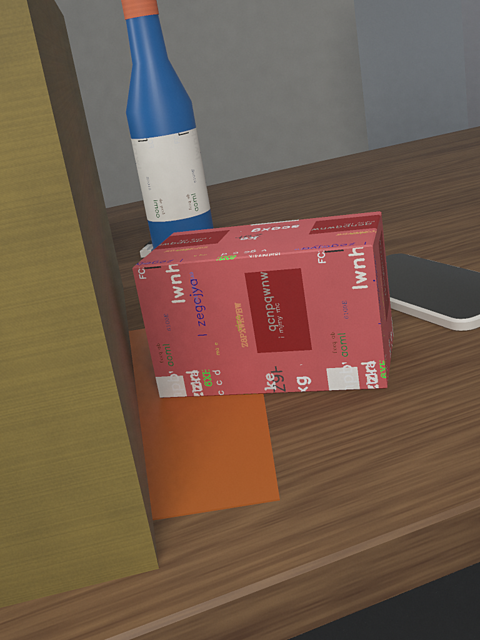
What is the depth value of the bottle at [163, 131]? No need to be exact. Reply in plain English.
Its depth is about 0.67 m.
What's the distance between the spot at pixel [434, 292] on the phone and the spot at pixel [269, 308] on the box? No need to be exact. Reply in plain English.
0.15 m or so.
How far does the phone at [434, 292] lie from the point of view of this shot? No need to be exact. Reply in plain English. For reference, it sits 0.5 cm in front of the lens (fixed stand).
It looks closer to 0.5 m, so I'd double-check that 0.5 cm.
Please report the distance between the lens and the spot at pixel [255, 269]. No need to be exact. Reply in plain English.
The spot at pixel [255, 269] sits about 0.39 m away.
